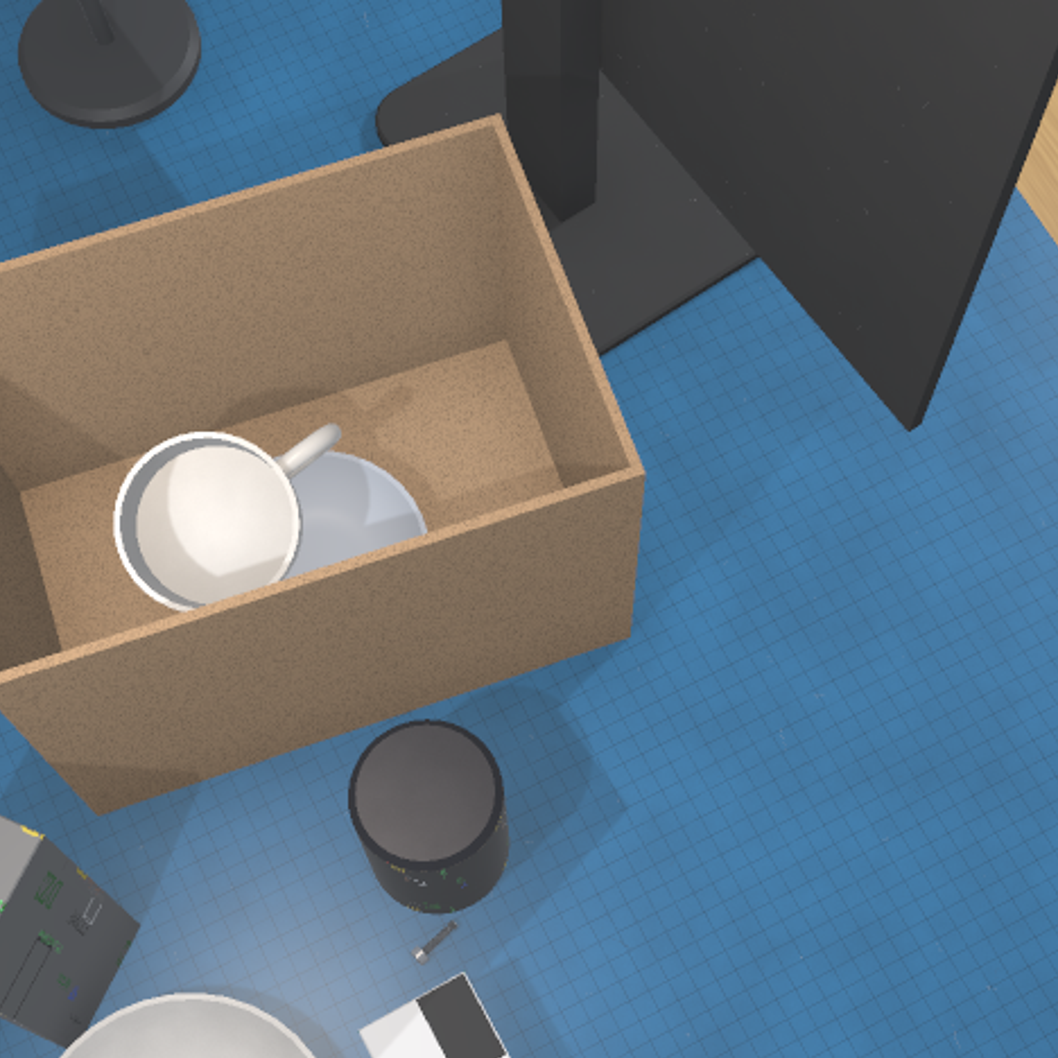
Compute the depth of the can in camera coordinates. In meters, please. Approximately 0.906 m.
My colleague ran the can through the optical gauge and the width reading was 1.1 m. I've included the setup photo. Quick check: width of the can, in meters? I think there's been a mix-up: it looks like 0.07 m, not 1.1 m.
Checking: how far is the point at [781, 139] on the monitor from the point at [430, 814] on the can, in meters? That's roughly 0.354 m.
